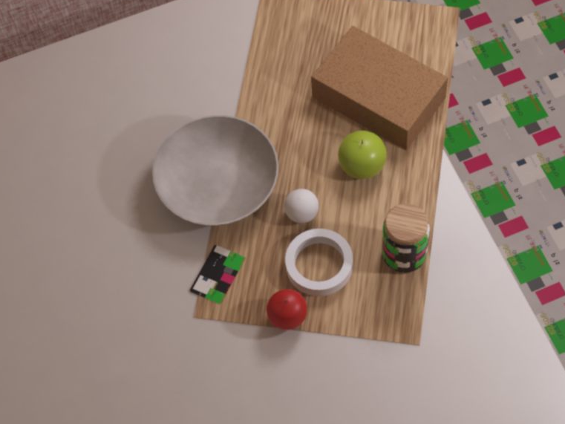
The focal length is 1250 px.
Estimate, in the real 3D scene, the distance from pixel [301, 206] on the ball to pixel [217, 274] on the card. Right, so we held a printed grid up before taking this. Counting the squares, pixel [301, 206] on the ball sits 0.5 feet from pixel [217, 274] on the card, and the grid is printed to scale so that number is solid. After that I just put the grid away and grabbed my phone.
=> 0.5 feet
